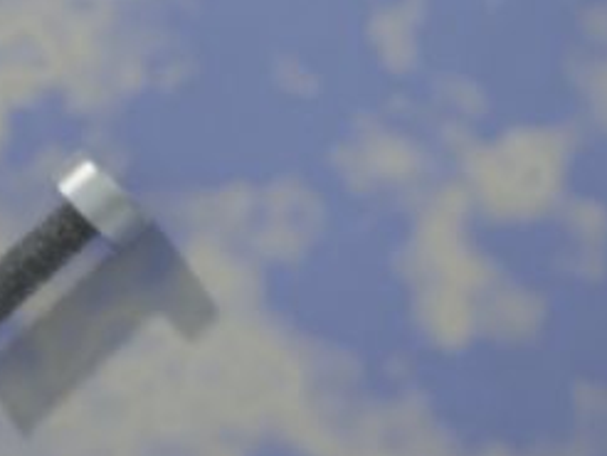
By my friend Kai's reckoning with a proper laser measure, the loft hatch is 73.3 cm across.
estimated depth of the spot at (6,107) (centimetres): 14.8
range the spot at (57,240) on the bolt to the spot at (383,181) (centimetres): 5
